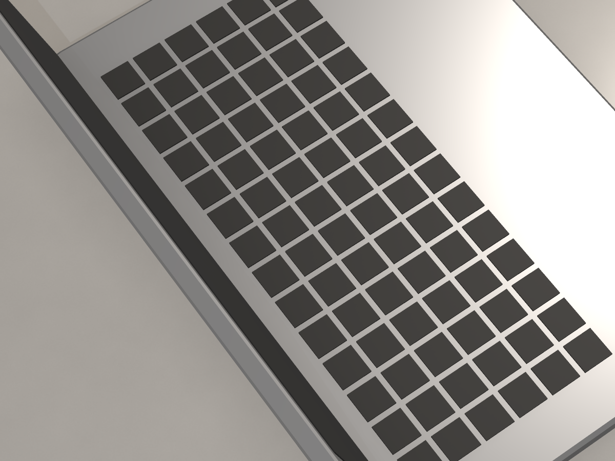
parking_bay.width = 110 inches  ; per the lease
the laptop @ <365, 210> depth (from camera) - 33.3 inches
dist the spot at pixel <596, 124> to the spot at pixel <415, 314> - 5.4 inches
